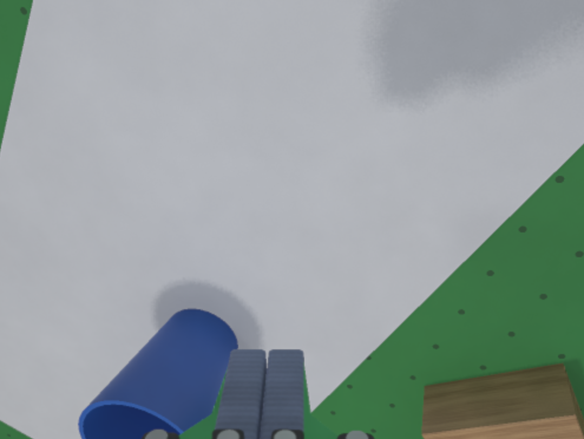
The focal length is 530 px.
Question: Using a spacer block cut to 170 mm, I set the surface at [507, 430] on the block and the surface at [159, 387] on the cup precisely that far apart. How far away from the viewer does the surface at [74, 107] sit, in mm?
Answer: Roughly 267 mm

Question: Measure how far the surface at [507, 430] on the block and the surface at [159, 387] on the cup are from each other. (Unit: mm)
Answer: 170 mm

